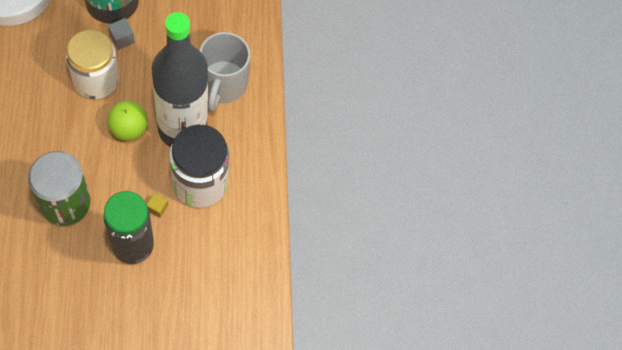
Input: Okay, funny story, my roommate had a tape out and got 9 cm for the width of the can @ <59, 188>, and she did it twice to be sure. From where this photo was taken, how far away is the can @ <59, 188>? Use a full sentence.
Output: Relative to the camera, the can @ <59, 188> sits at a depth of 156 cm.
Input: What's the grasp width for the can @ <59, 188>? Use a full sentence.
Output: For the can @ <59, 188>, the width is 9 cm.
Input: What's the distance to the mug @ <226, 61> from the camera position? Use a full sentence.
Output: The mug @ <226, 61> has a depth from the camera of 182 cm.
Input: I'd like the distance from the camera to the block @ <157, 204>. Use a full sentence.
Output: Measured from the camera, the block @ <157, 204> is 166 cm away.
